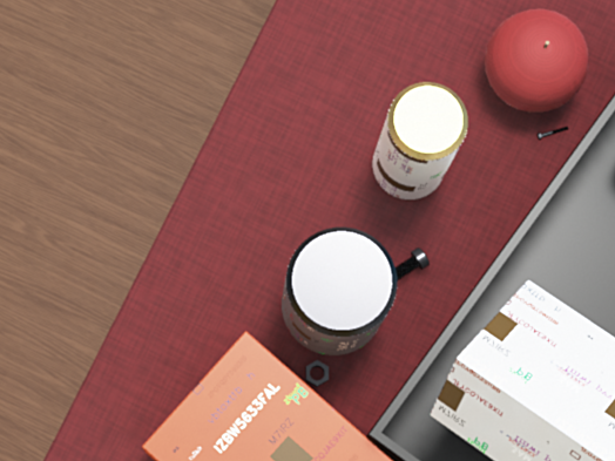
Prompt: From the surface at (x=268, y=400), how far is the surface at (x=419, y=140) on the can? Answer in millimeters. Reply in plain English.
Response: roughly 205 millimeters

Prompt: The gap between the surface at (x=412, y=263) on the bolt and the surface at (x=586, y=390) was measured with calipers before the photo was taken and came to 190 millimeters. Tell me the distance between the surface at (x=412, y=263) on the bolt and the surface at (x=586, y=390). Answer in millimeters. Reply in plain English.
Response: The answer is 190 millimeters.

